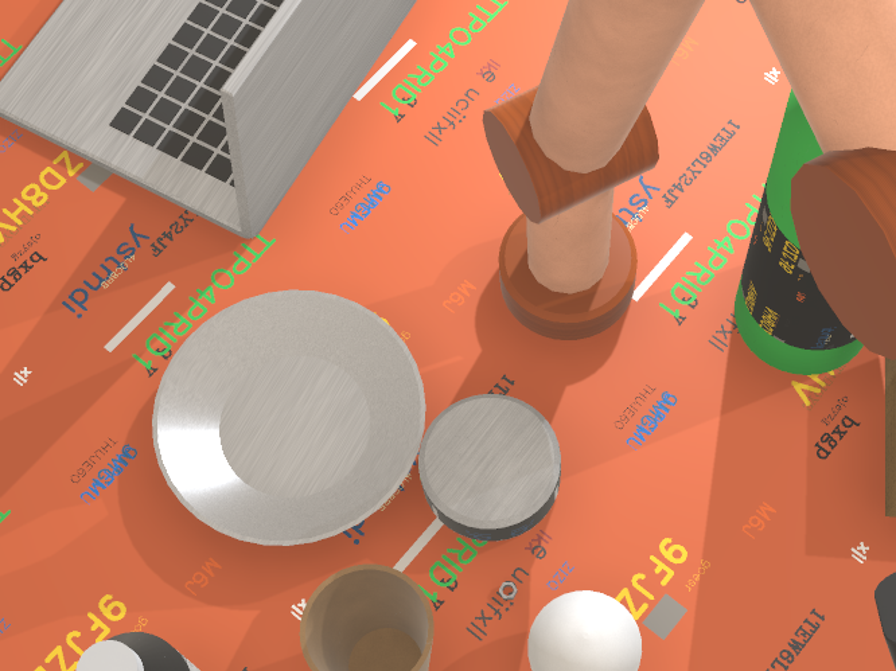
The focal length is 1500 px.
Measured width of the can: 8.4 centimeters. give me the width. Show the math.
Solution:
Real size ≈ 8.4 cm, as given
No estimate is needed, so the answer is 8.4 cm.
